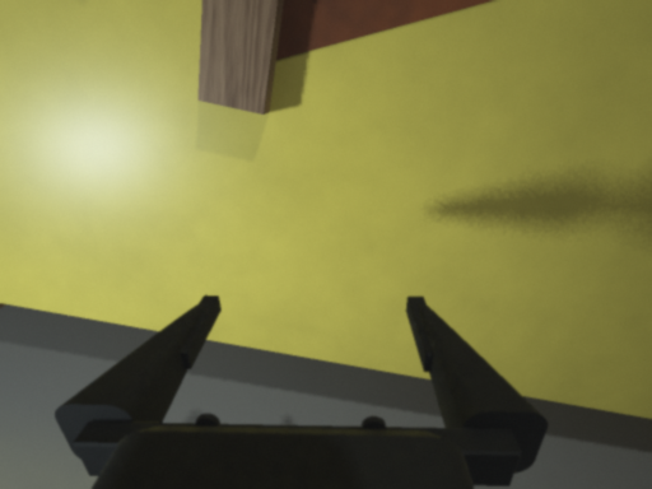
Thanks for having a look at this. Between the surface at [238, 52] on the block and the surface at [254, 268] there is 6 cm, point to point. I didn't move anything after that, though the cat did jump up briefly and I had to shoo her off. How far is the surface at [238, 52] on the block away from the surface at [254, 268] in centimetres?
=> 6 cm
